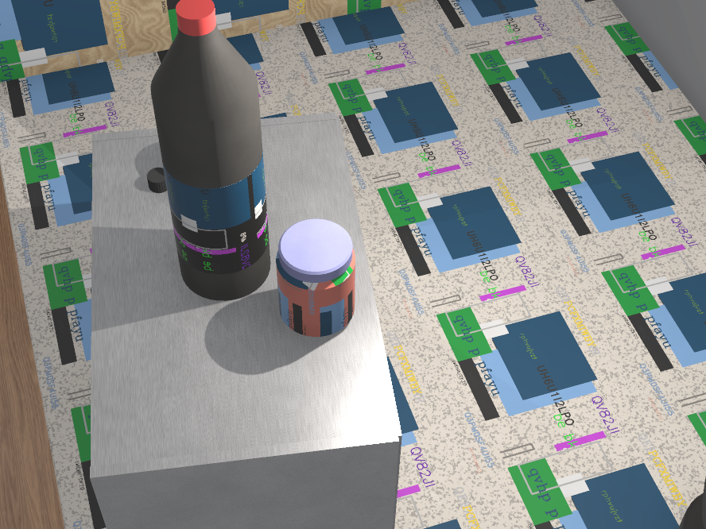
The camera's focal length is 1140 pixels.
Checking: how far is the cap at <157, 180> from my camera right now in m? 1.169 metres
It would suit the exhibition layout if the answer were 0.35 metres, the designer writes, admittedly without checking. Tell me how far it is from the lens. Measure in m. 1.169 metres
